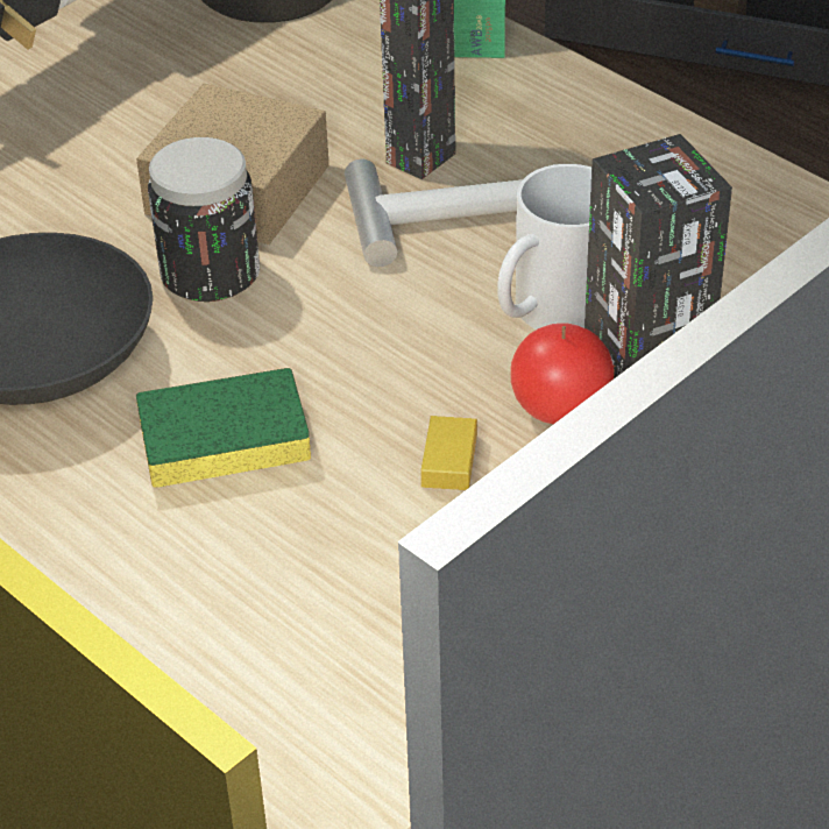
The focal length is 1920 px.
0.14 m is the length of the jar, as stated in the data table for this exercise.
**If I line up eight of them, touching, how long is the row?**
1.12 m

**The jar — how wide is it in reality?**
roughly 0.09 m

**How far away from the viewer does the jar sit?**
roughly 1.6 m

